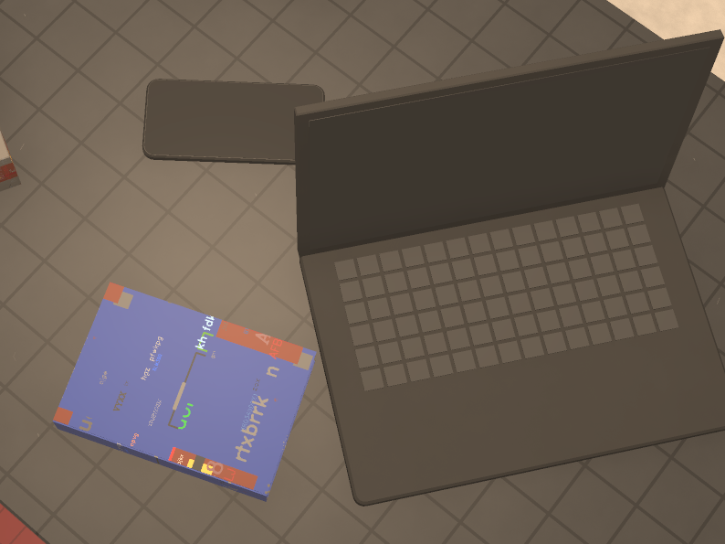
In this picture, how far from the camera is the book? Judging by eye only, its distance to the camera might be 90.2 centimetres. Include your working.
Physical size ≈ 17.6 cm
Edge pixels: (81, 353), (291, 426)
Size in the image = √((291 − 81)² + (426 − 353)²) = 222 px
Focal length ≈ 1320 px
Distance = focal length × physical size ÷ size in the image = 1320 × 17.6 ÷ 222 = 104.6 cm
